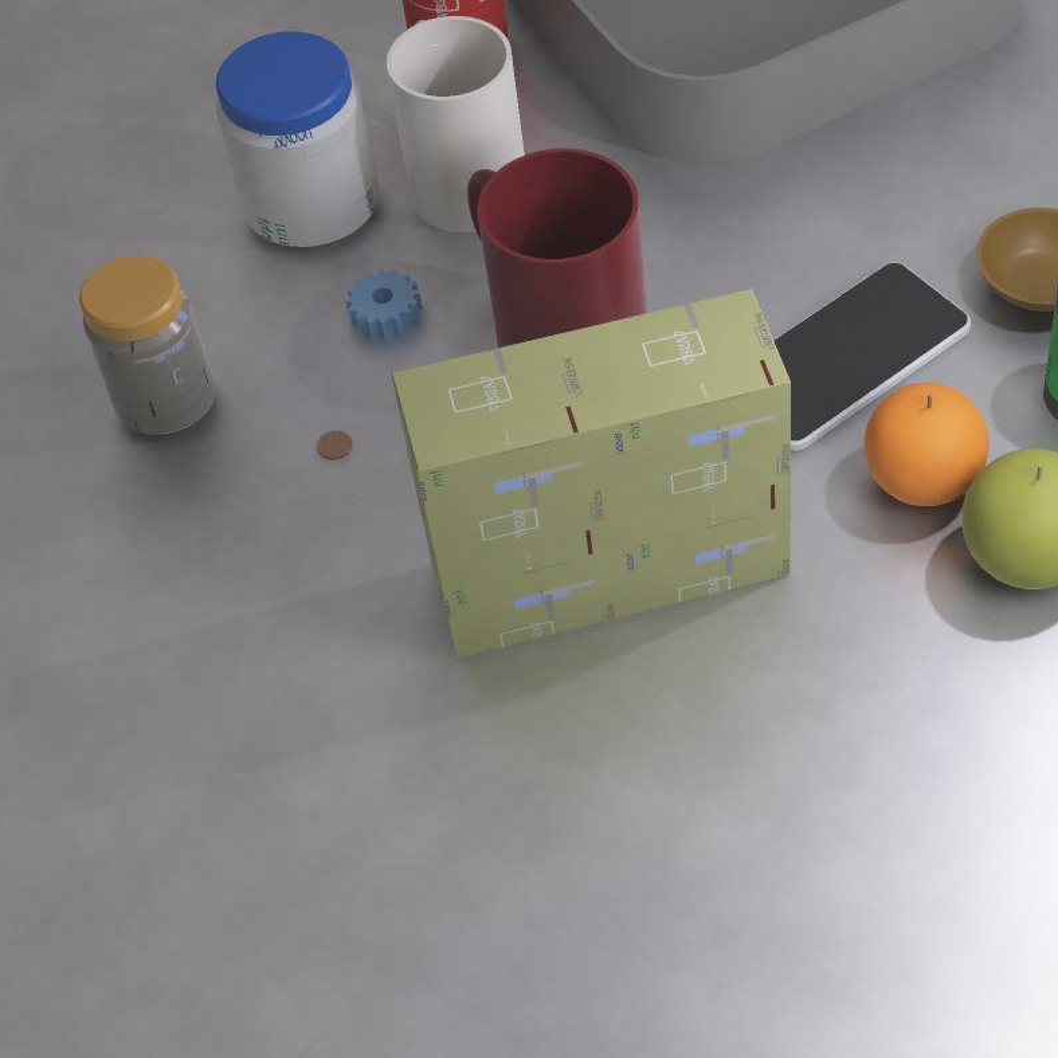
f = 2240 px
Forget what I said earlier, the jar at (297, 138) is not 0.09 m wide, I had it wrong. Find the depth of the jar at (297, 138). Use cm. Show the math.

Actual size: about 8.3 cm
Opposite edges: (229, 156), (364, 122)
Size in pixels = sqrt((364 - 229)^2 + (156 - 122)^2) = 139 px
Depth = focal length * actual size / size in pixels = 2240 * 8.3 / 139 = 133.8 cm
